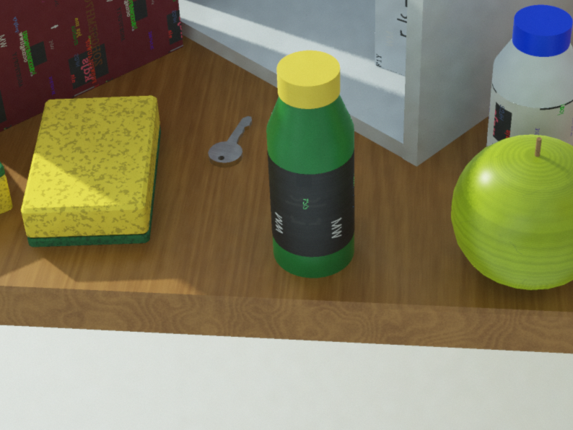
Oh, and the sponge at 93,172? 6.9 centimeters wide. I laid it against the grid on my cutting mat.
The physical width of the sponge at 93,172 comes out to 6.9 centimeters.
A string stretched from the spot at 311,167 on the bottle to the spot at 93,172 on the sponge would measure 14 centimeters.
